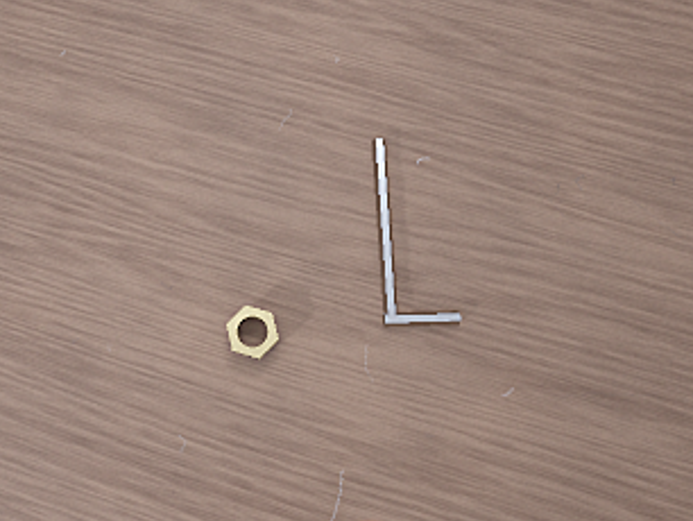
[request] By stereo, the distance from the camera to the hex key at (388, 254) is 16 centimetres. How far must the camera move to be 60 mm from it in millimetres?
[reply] It works out to 100 mm.
